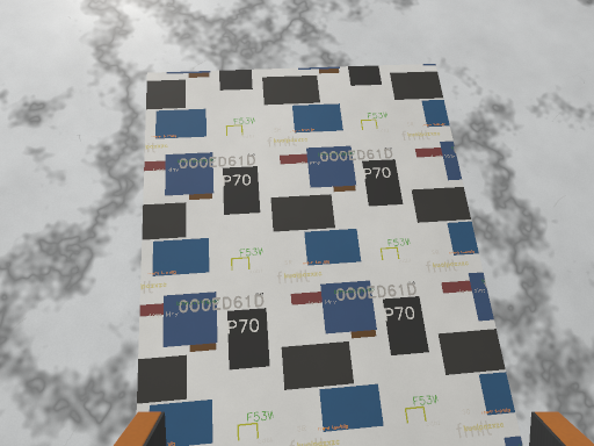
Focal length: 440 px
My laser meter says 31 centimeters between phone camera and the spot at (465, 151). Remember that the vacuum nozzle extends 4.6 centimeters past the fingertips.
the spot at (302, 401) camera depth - 24.9 centimeters
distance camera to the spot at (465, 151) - 31 centimeters
